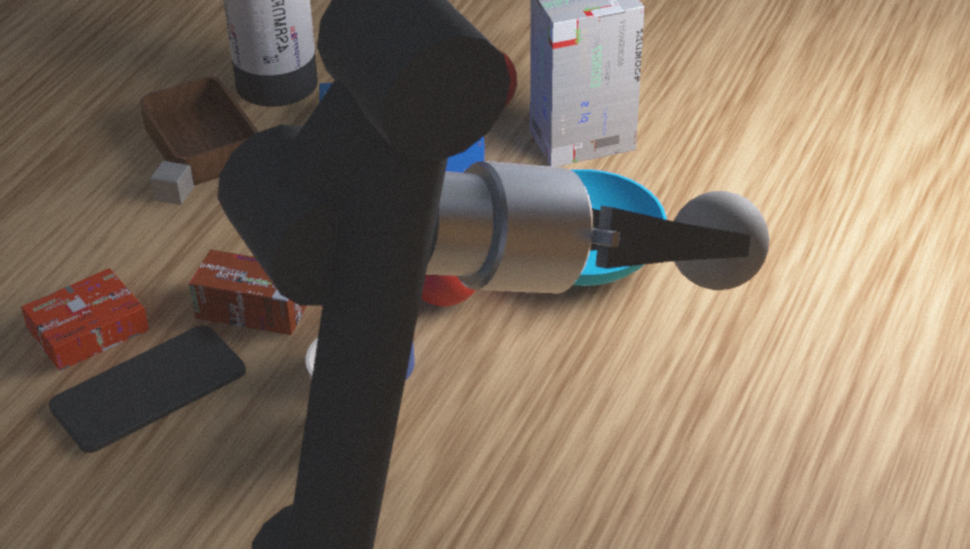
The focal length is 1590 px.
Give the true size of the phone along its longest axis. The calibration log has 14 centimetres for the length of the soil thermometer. I make the phone about 15.6 centimetres.
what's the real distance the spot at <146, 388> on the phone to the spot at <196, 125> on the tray Looks like 38.8 centimetres.
